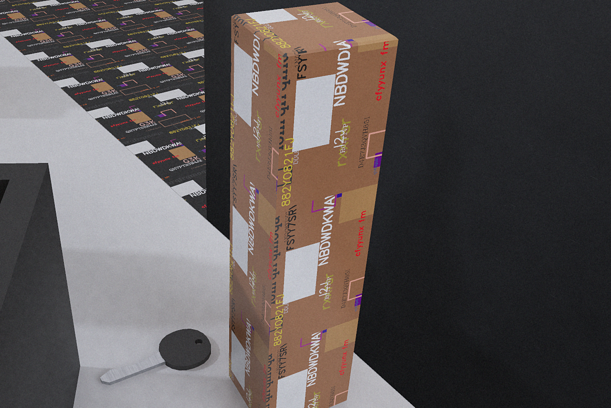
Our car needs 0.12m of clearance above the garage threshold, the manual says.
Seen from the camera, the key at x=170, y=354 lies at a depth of 0.369m.
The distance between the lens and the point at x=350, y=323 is 0.323m.
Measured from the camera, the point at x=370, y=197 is 0.286m away.
